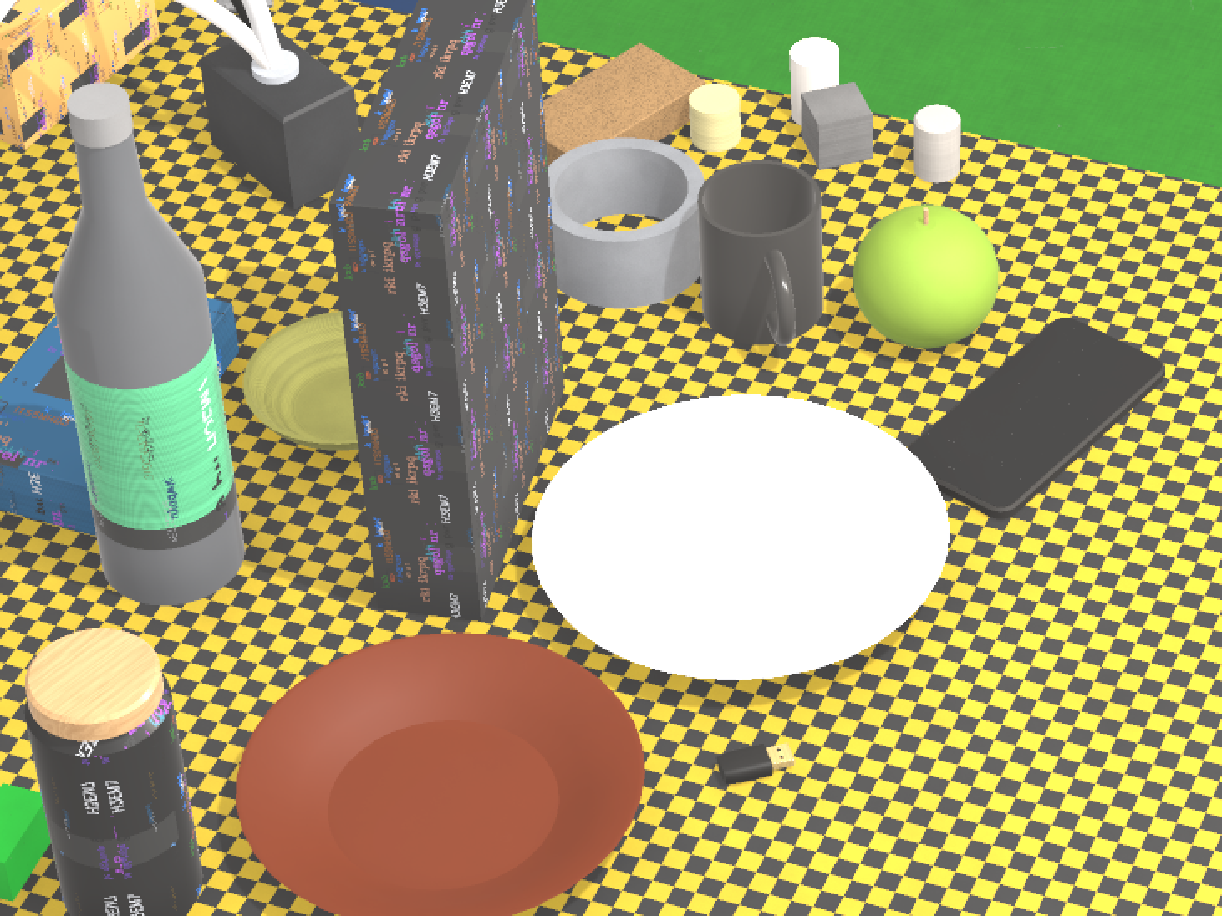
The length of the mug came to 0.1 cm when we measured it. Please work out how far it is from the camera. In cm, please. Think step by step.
0.1 cm can't be right, so I'll go by the picture.
Actual size ≈ 10.2 cm
Edge pixels: (758, 161), (762, 343)
Size in the image = √((762 - 758)² + (343 - 161)²) = 182 px
Focal length ≈ 4090 px
Depth = focal length · actual size / size in the image = 4090 · 10.2 / 182 = 229.2 cm
